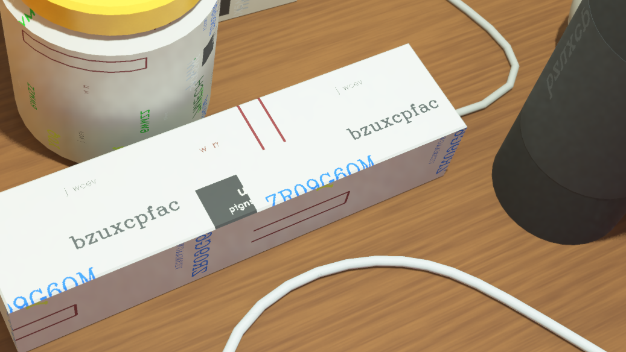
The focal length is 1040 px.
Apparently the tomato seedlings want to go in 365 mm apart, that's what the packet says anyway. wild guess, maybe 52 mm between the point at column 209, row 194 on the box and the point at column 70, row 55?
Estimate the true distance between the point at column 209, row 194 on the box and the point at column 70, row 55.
72 mm
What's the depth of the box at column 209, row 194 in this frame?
387 mm
